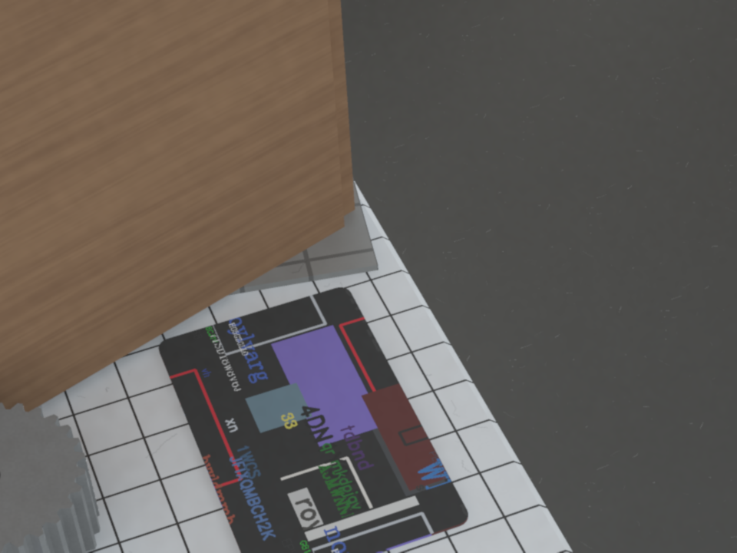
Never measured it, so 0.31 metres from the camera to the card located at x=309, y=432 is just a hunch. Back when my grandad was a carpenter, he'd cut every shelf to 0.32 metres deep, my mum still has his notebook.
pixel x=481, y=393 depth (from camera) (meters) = 1.69
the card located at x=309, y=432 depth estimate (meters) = 0.44
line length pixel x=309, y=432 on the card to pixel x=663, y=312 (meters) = 1.35
